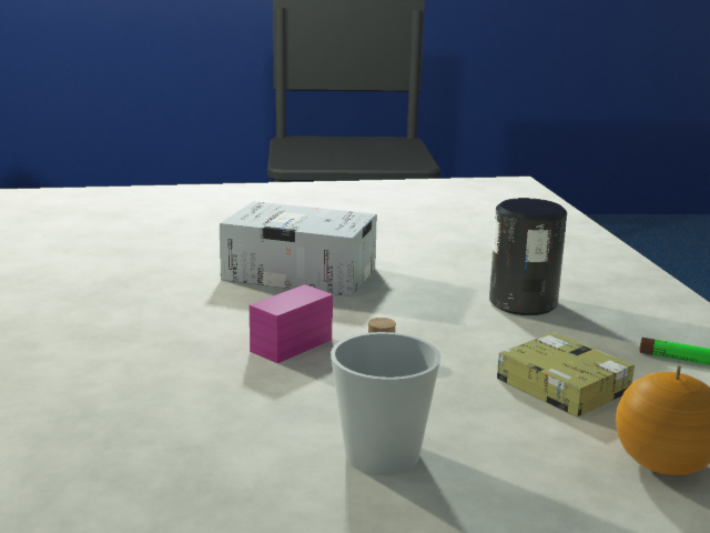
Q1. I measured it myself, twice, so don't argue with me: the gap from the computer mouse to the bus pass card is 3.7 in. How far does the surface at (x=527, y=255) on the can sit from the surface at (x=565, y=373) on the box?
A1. approx. 7.6 in

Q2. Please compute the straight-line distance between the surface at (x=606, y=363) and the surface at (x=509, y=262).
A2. approx. 7.3 in

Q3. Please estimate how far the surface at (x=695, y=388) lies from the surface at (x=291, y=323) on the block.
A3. approx. 14.1 in

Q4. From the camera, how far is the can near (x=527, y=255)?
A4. approx. 37.3 in

